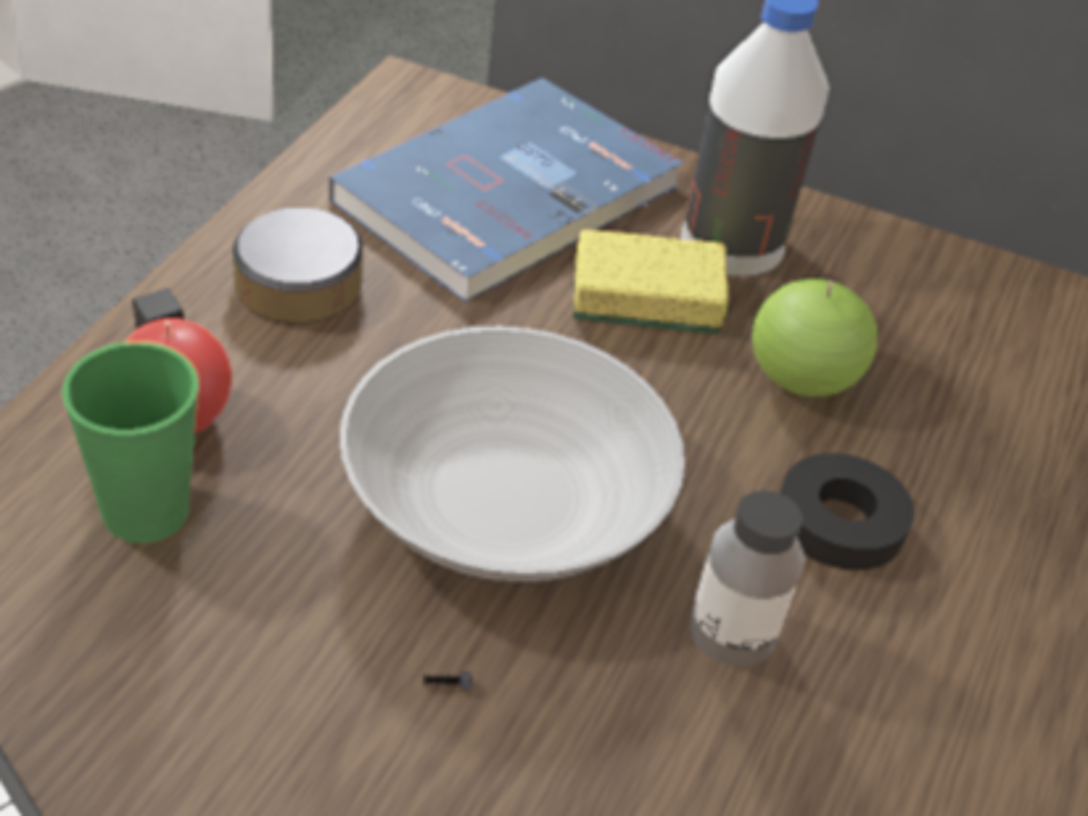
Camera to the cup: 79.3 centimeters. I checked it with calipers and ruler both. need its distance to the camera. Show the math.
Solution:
Distance from the camera = 79.3 cm (given)
So the depth is 79.3 cm.
